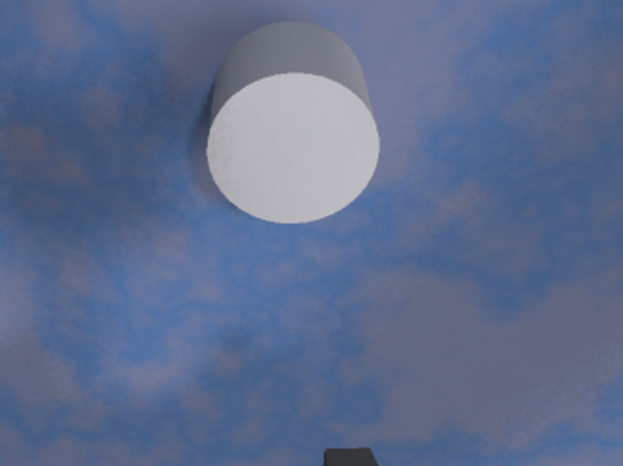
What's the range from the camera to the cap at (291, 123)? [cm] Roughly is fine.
Approx. 14cm.
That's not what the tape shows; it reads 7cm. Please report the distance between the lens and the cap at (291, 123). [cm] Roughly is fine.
7cm.
